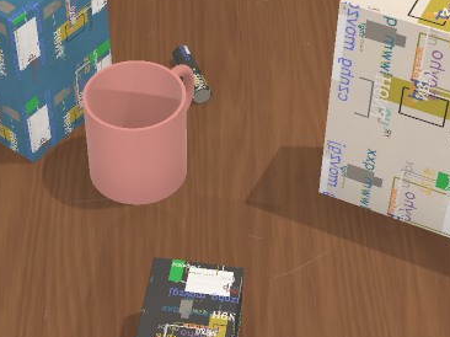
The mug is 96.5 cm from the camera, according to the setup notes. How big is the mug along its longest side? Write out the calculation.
Depth ~ 96.5 cm (as stated)
Endpoints: (138, 60), (138, 203)
Apparent size = 203 - 60 = 143 px
Focal length ~ 1220 px
True size = depth * apparent size / focal length = 96.5 * 143 / 1220 = 11.3 cm
